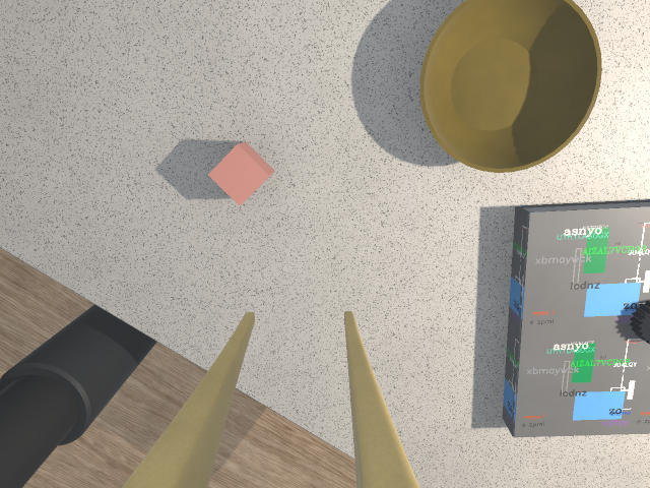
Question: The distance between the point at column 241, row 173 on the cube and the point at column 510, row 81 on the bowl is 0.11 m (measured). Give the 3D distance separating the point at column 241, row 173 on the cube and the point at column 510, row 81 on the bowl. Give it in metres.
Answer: 0.11

